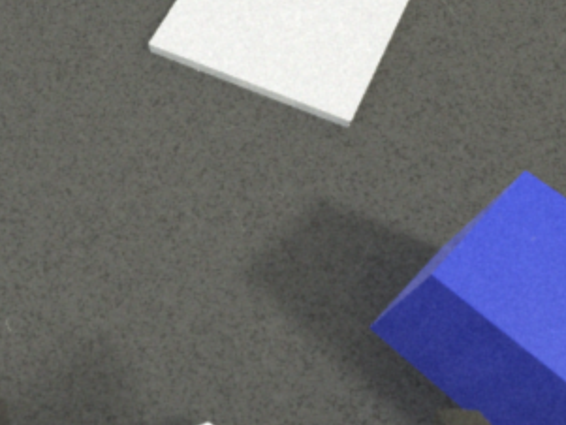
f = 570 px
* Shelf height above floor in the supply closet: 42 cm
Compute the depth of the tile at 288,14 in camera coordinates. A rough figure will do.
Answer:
30 cm.
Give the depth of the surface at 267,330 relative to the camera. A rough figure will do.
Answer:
23 cm.
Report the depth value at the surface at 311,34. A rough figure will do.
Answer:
29 cm.
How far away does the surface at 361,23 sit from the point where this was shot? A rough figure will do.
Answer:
30 cm.
